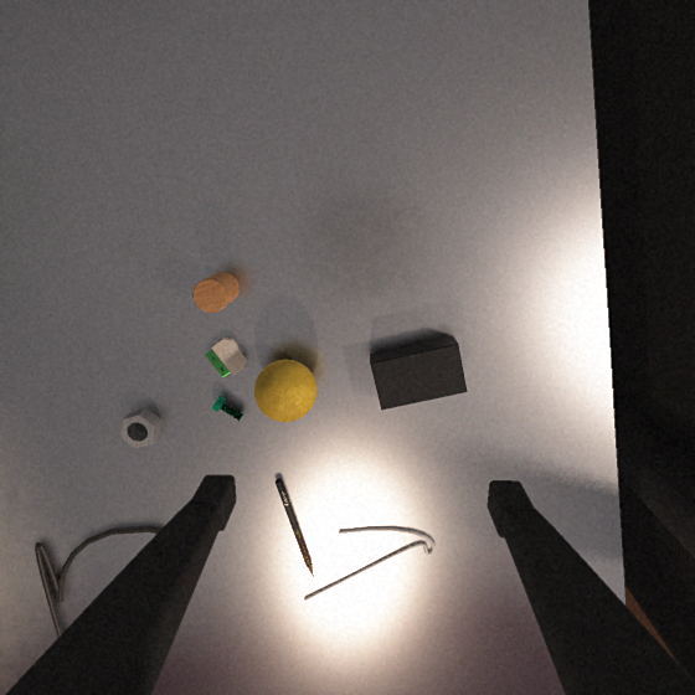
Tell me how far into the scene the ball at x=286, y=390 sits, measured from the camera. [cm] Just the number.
42.4

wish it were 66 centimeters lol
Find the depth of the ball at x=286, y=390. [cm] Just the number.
42.4

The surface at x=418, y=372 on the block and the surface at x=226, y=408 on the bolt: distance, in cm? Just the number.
18.7

